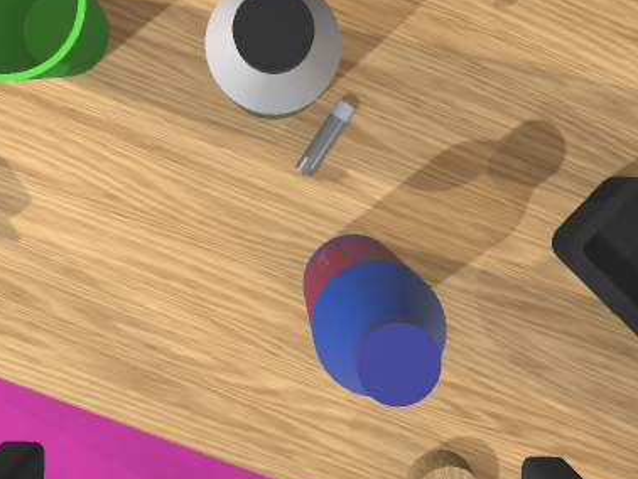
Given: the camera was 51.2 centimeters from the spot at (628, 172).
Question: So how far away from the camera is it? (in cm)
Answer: 51.2 centimeters

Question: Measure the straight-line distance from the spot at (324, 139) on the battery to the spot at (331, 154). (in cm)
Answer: 1.6 centimeters

